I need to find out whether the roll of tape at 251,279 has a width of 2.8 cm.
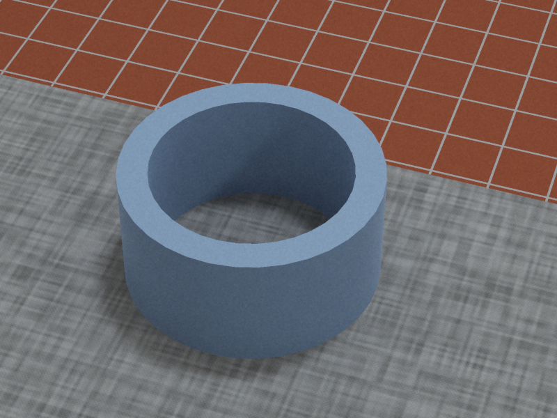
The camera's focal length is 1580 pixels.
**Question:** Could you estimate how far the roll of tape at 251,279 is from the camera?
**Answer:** Looks like 54.3 cm.

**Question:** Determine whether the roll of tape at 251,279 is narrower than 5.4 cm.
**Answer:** Nope

